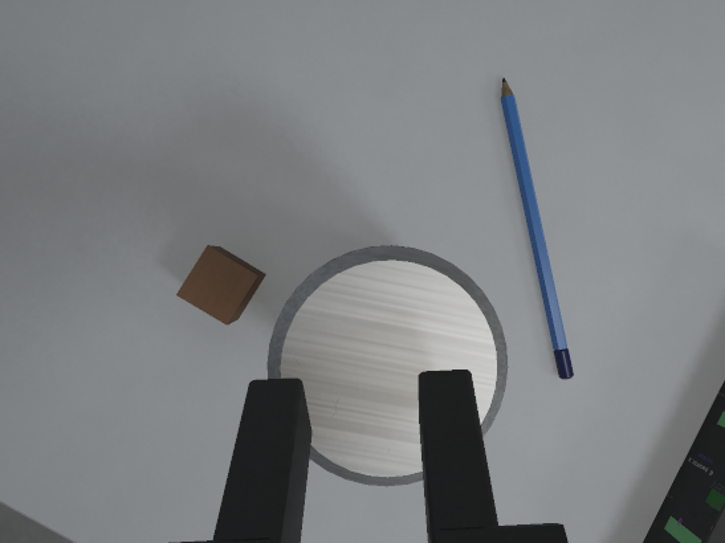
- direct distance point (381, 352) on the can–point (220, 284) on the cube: 117 millimetres.
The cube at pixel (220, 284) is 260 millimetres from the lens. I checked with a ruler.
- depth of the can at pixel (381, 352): 162 millimetres.
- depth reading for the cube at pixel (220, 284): 260 millimetres.
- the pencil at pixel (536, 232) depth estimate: 280 millimetres.
